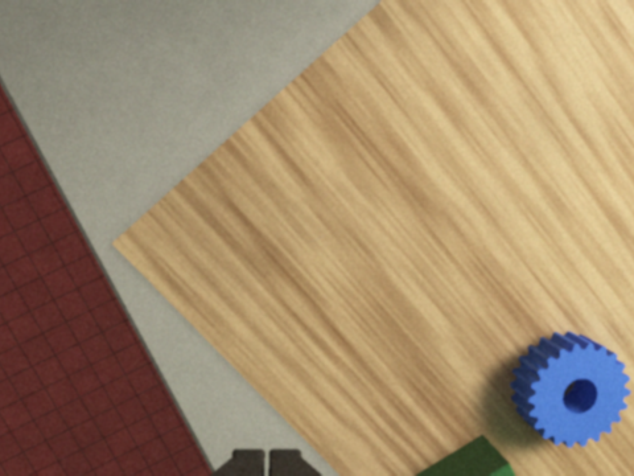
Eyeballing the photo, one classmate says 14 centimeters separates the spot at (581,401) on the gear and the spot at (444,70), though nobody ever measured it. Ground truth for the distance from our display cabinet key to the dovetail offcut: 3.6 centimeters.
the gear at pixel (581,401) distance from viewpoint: 32 centimeters.
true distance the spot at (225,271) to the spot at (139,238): 4 centimeters.
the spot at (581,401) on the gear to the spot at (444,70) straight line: 17 centimeters.
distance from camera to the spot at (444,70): 29 centimeters.
